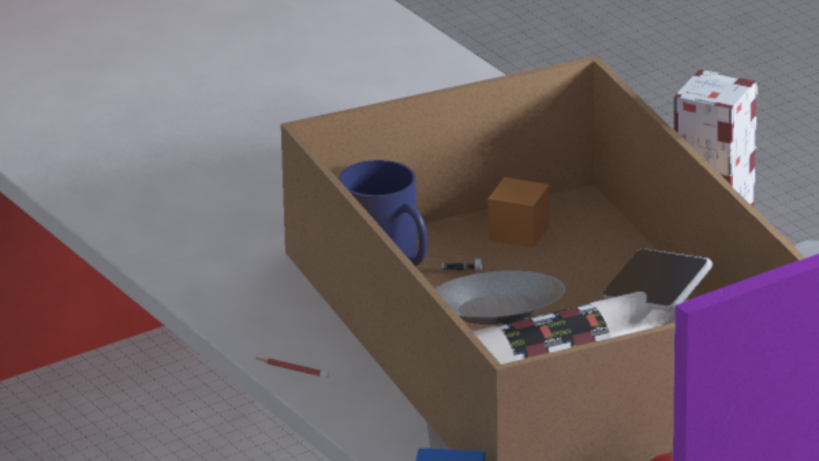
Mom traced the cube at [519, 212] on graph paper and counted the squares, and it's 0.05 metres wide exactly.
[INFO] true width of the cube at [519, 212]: 0.05 metres
